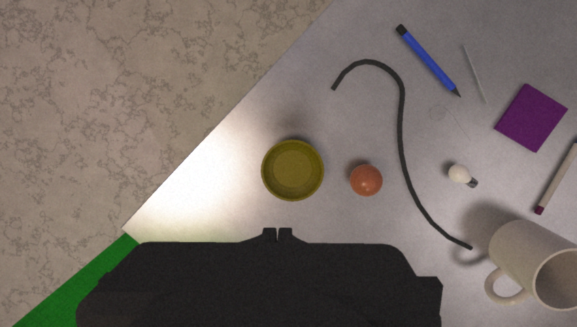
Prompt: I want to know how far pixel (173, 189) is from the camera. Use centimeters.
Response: Approximately 41.4cm

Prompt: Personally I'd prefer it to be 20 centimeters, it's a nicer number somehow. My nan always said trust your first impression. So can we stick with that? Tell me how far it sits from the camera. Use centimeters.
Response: Approximately 41.4cm

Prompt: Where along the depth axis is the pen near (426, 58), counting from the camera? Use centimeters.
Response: Approximately 36.7cm

